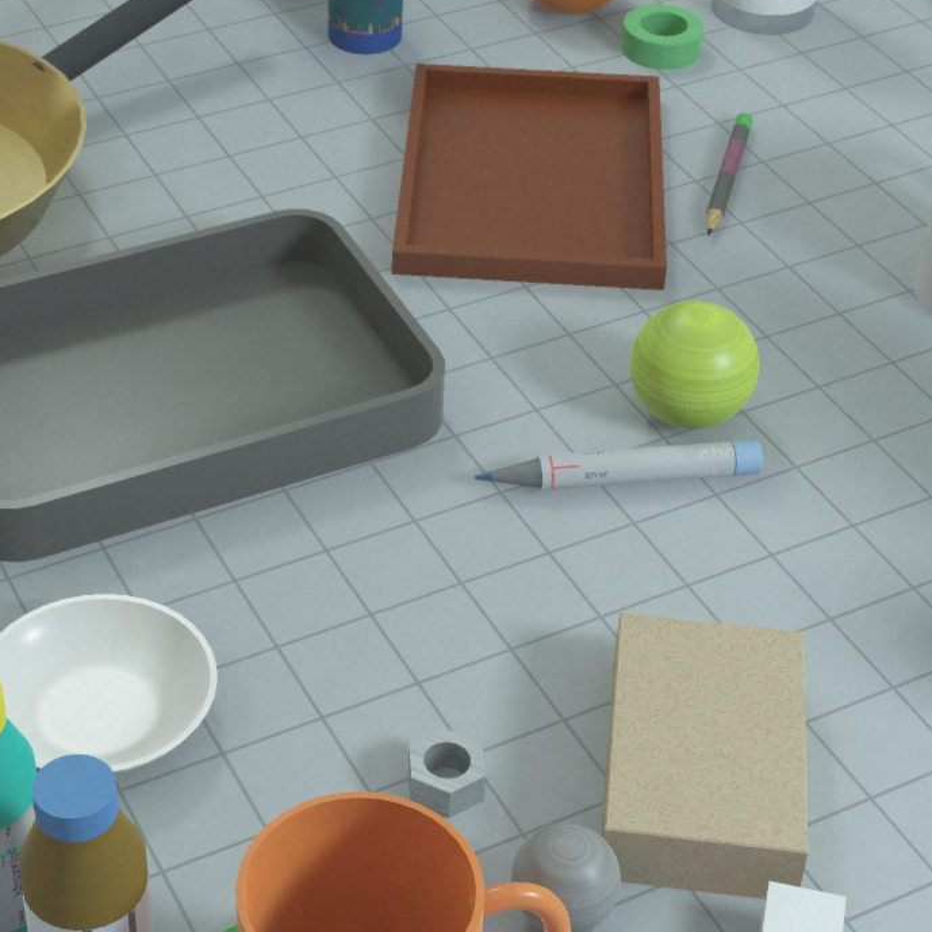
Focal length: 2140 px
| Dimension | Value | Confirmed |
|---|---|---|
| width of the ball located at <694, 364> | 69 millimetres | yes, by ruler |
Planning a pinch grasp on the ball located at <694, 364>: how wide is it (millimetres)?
69
